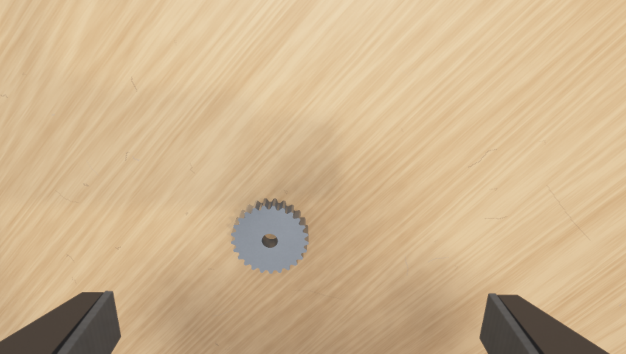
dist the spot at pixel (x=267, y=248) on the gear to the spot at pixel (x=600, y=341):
0.195 metres
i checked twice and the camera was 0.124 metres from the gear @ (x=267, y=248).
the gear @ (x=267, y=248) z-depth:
0.124 metres
